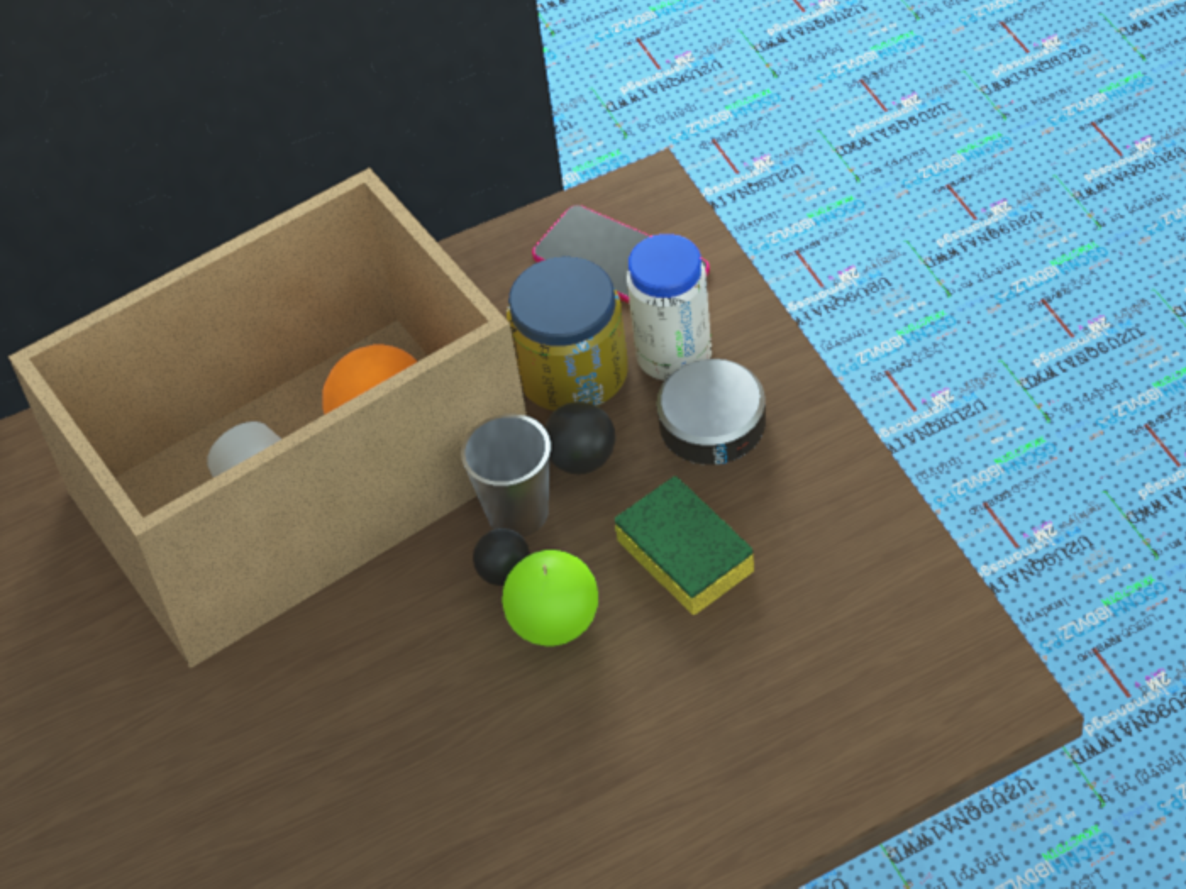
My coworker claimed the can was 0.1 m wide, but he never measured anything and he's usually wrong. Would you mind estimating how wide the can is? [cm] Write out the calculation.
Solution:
Distance from the camera: about 182.8 cm
Opposite edges: (658, 412), (764, 412)
Size in pixels = 764 - 658 = 106 px
Focal length: about 2340 px
Physical size = distance from the camera * size in pixels / focal length = 182.8 * 106 / 2340 = 8.3 cm
